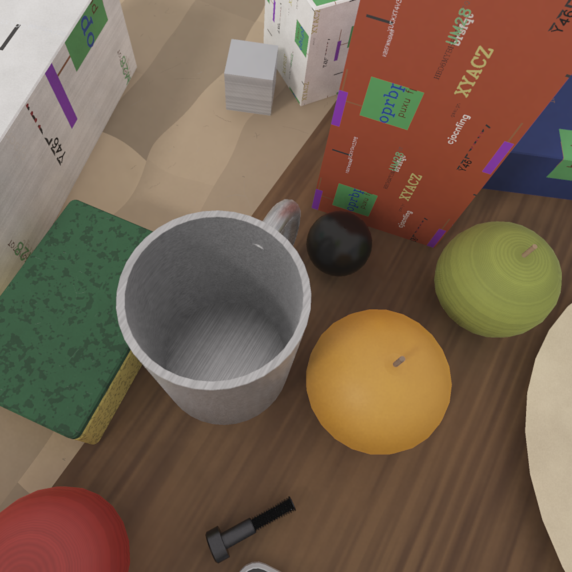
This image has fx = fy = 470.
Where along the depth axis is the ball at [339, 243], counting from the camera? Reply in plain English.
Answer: 27cm from the camera.
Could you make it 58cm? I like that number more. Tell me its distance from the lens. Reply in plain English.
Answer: Around 27cm.
